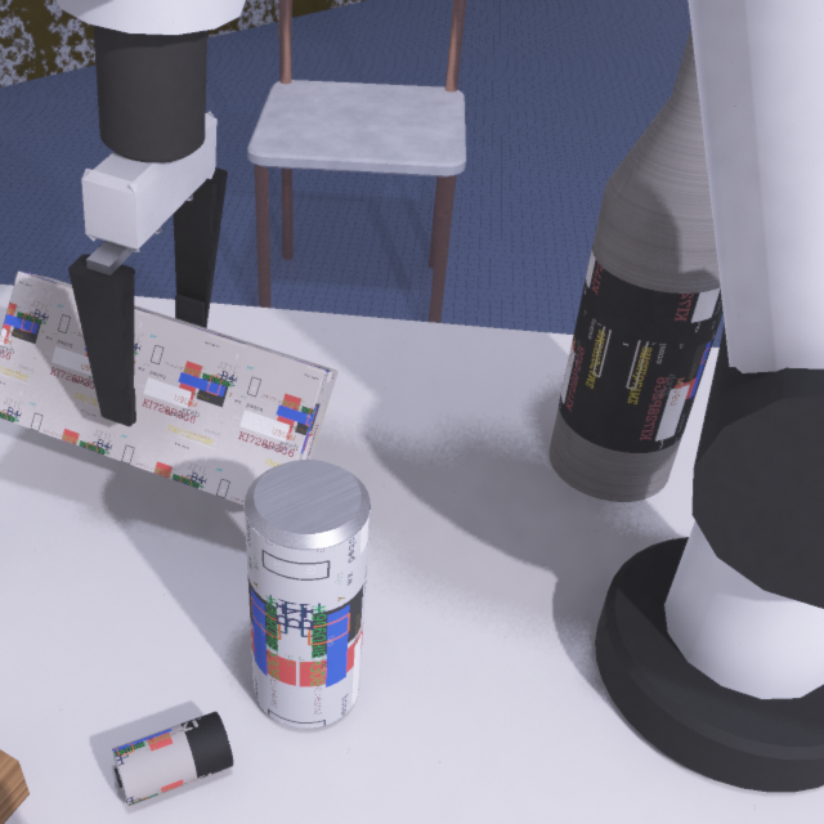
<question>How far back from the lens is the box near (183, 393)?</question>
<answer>About 53 cm</answer>
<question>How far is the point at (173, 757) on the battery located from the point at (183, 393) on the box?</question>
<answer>About 19.3 cm</answer>
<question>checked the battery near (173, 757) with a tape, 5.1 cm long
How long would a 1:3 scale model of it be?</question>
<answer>1.7 cm</answer>
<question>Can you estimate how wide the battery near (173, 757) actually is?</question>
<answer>About 2.5 cm</answer>
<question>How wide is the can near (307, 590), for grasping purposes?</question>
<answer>About 5 cm</answer>
